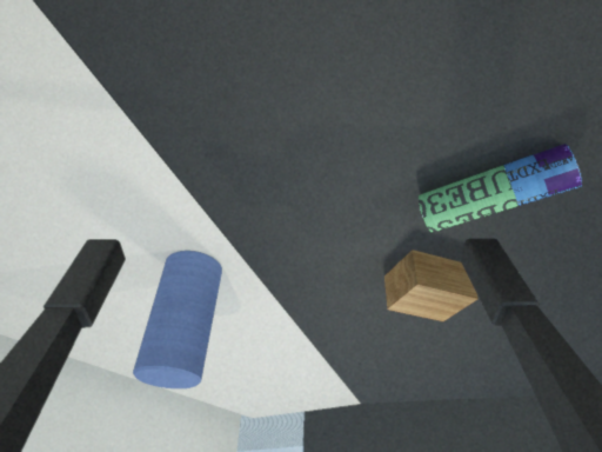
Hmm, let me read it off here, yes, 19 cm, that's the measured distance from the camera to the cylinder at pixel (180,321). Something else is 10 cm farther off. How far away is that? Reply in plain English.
It works out to 29 cm.

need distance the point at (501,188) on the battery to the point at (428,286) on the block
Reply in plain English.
It comes to 6.4 cm.

